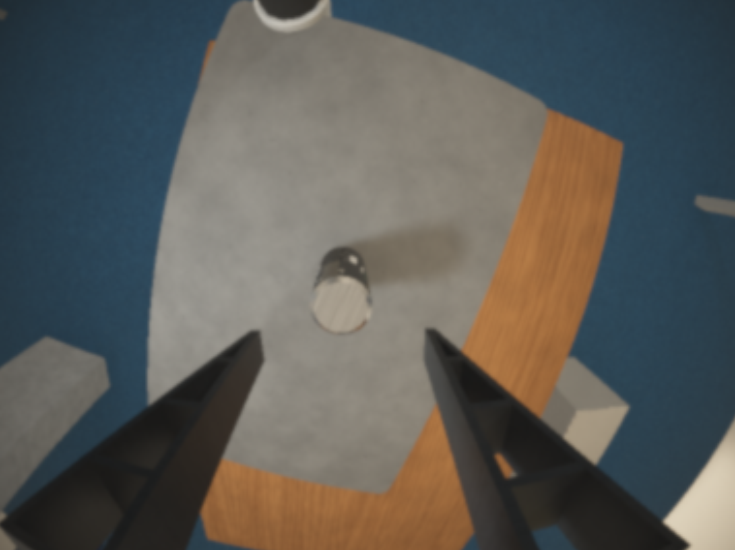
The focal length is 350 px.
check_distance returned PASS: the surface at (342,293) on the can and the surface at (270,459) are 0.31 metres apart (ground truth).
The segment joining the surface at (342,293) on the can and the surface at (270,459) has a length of 0.31 metres.
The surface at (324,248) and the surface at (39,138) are 1.44 metres apart.
